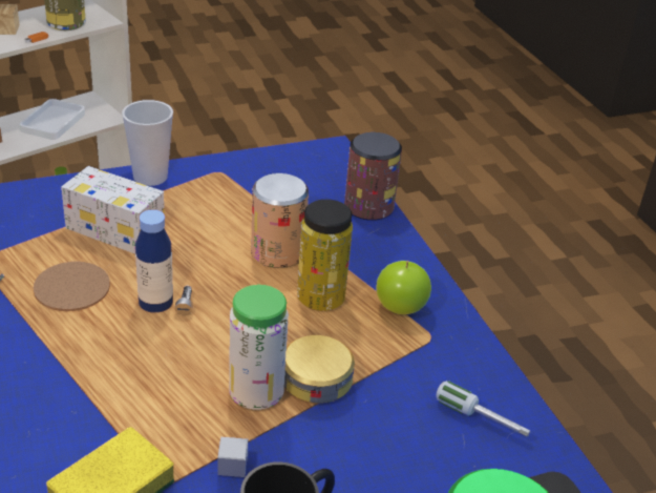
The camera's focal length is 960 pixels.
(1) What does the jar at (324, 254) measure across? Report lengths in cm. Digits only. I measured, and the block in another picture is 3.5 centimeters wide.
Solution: 6.1
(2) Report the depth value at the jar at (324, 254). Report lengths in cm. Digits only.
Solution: 117.9
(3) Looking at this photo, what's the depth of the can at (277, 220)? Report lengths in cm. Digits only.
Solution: 125.7
